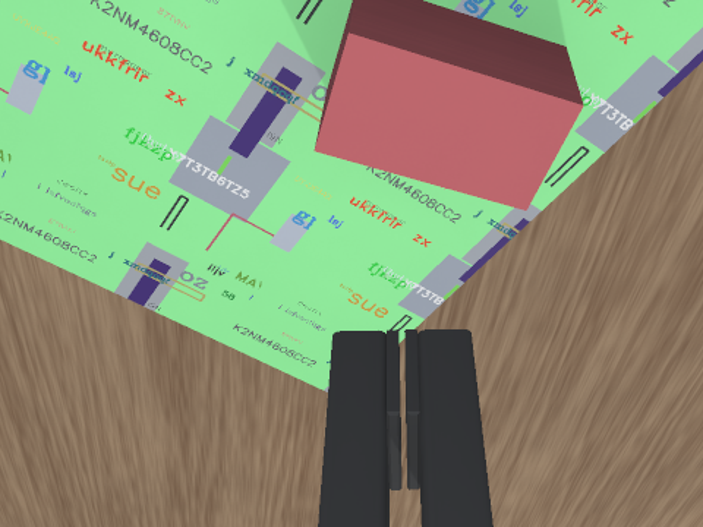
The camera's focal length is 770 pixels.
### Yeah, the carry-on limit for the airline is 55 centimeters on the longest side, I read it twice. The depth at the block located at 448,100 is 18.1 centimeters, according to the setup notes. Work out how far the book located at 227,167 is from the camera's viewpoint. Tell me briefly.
The depth is 23.7 centimeters.

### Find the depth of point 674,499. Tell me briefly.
It's 37.9 centimeters away.

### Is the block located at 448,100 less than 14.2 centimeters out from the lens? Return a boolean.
False

